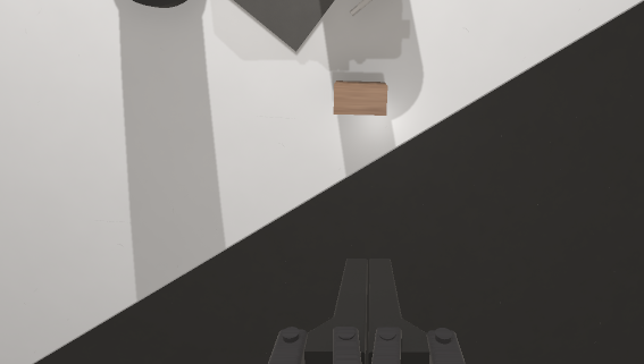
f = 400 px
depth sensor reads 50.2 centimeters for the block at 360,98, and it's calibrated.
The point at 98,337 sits 218.3 centimeters from the camera.
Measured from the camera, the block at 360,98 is 50.2 centimeters away.
